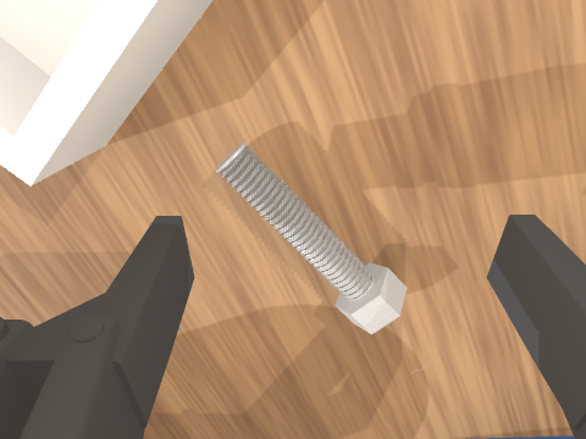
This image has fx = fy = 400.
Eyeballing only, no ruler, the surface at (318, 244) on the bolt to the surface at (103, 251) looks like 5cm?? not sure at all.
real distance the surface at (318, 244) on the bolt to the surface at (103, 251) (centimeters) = 7.4
